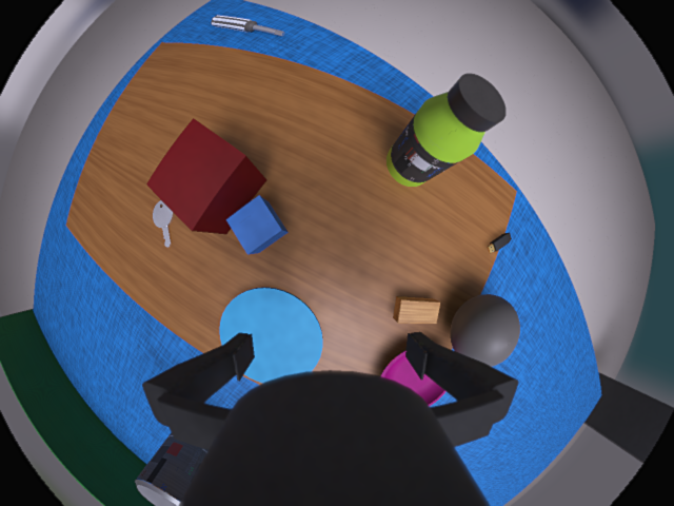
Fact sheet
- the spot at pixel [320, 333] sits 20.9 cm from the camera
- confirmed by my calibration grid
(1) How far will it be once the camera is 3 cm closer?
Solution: 17.9 cm
